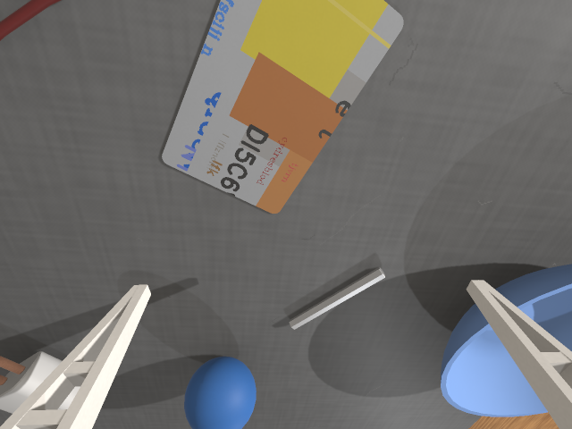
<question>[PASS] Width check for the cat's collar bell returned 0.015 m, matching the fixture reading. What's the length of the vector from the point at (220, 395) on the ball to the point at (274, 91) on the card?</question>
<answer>0.16 m.</answer>
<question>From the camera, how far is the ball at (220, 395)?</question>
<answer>0.15 m.</answer>
